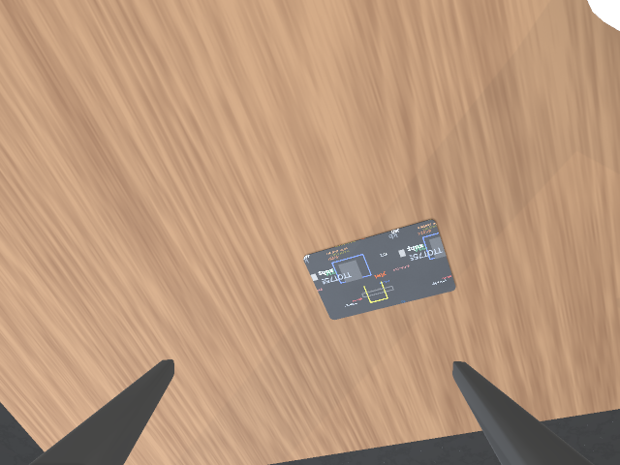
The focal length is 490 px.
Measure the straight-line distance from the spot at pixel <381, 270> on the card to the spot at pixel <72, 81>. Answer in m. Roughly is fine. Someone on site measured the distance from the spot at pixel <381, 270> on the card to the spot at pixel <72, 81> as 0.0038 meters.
I think there's been a mix-up: it looks like 0.21 meters, not 0.0038 meters.
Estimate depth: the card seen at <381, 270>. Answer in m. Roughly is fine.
~0.31 meters
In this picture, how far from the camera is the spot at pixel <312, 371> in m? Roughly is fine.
~0.36 meters
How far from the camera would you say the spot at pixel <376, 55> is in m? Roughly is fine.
~0.25 meters
